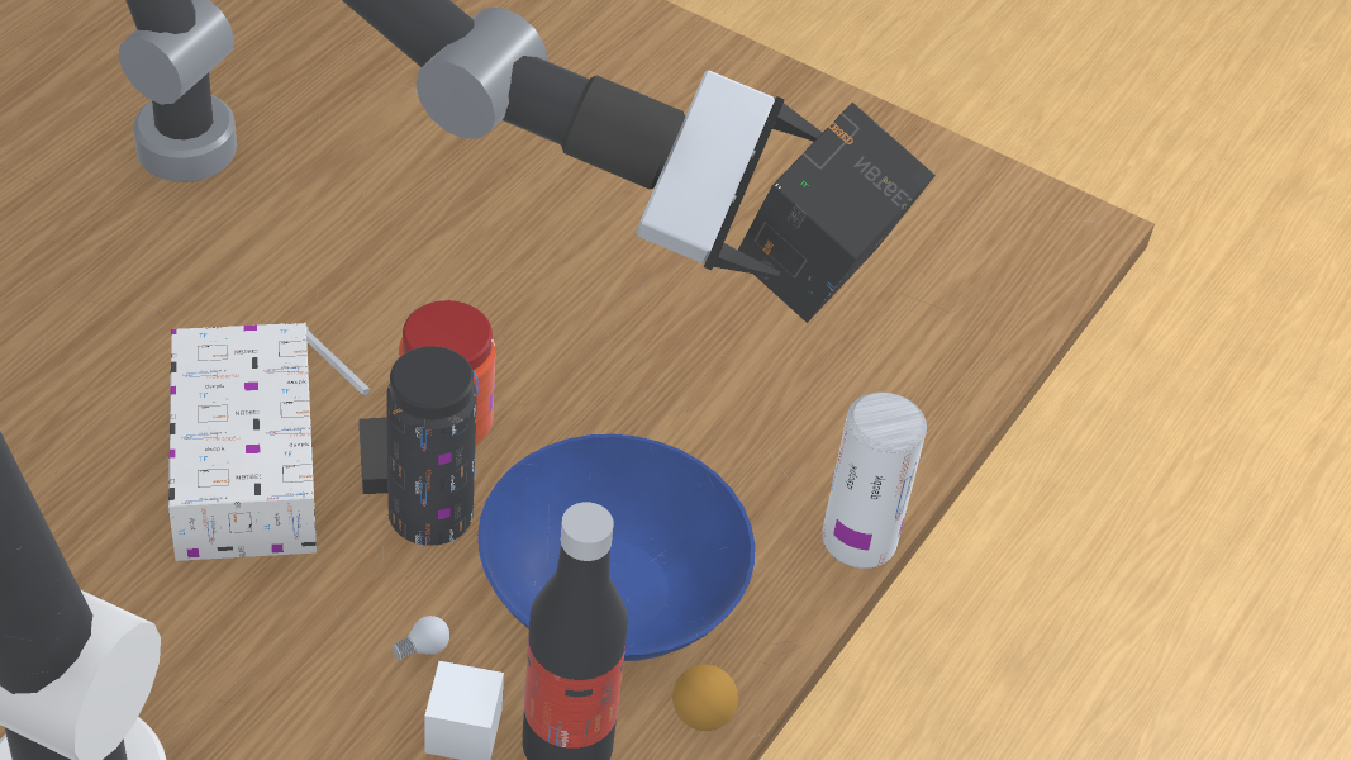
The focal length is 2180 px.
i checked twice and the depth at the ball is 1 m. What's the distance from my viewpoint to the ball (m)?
1

